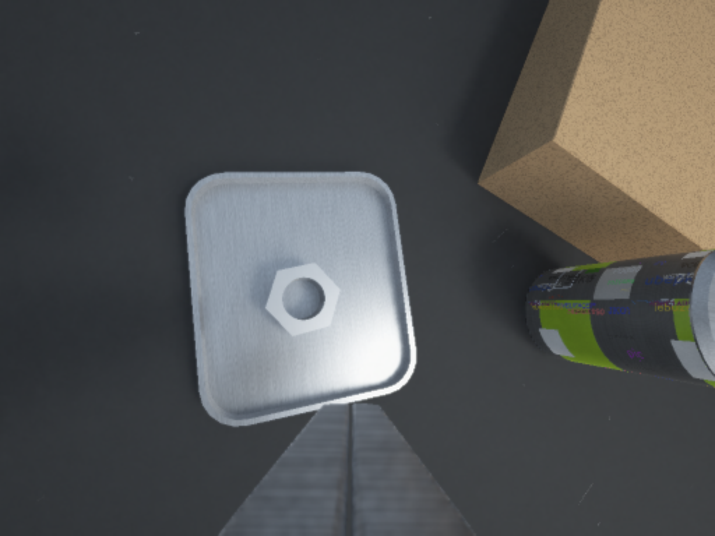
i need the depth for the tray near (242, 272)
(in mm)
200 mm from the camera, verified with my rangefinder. 200 mm
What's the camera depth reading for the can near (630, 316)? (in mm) 182 mm
